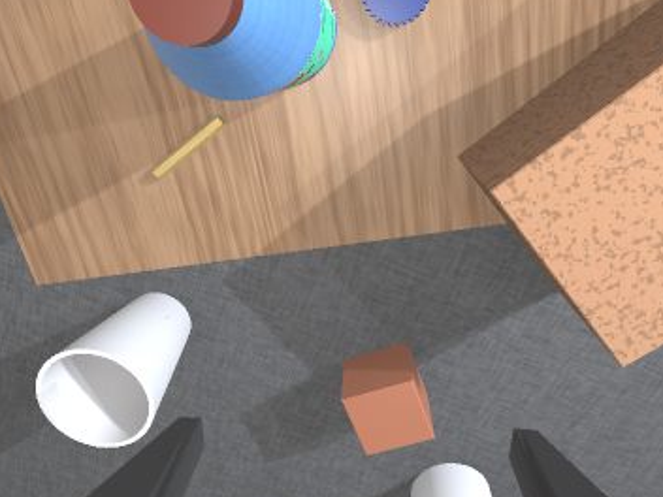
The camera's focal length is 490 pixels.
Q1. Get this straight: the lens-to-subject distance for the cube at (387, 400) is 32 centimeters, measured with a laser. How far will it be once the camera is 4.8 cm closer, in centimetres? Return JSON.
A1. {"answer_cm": 27.2}

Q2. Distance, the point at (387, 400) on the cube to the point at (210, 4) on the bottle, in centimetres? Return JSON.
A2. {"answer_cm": 25.7}

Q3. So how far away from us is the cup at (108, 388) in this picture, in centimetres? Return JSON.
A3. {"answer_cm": 32.8}

